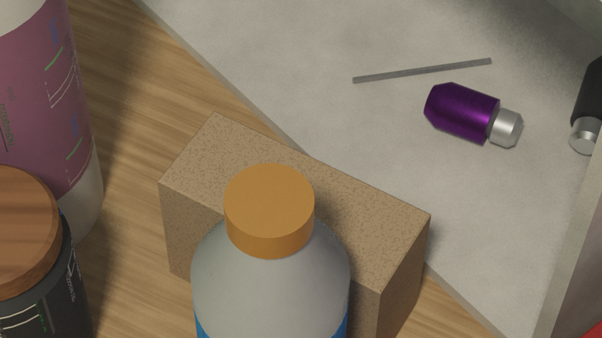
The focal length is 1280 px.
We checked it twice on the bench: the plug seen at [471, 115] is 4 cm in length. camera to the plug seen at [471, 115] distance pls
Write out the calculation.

Physical size ≈ 4.0 cm (your figure)
Opposite edges: (427, 98), (520, 133)
Size in the image = sqrt((520 - 427)^2 + (133 - 98)^2) = 99 px
Depth = focal length * physical size / size in the image = 1280 * 4.0 / 99 = 51.7 cm
